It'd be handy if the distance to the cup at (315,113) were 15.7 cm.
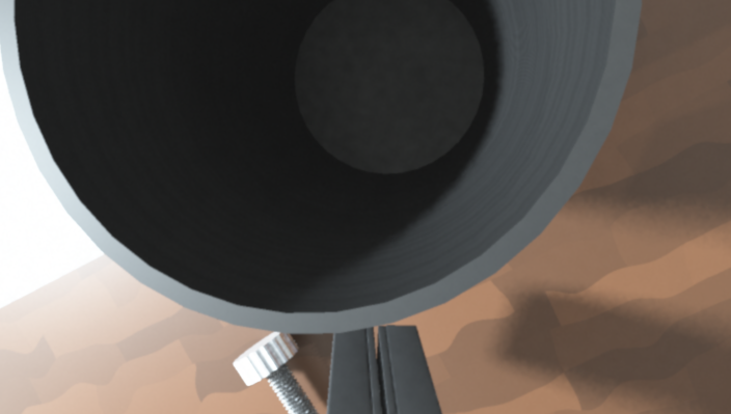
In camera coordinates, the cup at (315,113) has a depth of 18.2 cm.
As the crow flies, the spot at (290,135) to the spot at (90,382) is 12 cm.
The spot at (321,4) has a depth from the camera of 17.5 cm.
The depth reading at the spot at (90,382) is 21.2 cm.
